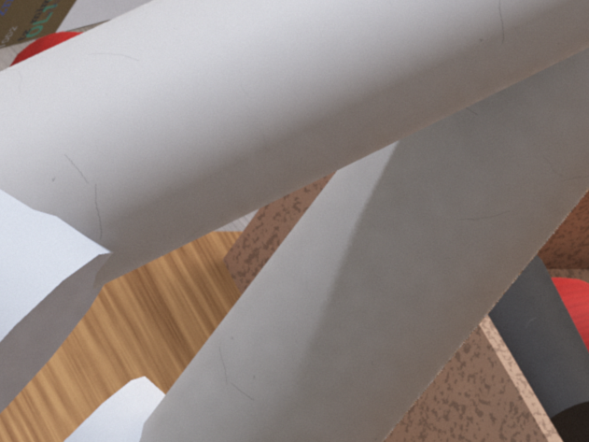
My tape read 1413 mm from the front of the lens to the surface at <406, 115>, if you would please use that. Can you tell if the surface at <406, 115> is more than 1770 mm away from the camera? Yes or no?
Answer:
no
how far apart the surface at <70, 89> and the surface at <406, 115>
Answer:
140 mm
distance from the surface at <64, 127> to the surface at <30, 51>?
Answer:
752 mm
